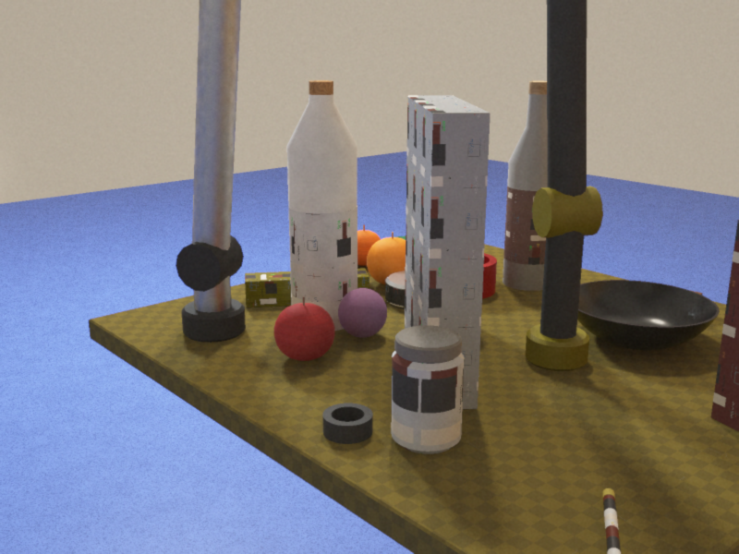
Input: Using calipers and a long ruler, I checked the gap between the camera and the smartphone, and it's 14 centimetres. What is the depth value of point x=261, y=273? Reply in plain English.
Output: I'd estimate 115.5 centimetres.
